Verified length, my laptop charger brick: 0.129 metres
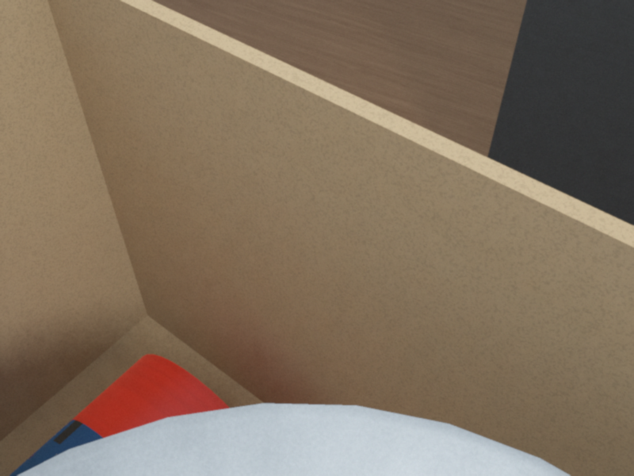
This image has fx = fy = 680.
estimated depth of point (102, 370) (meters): 0.377
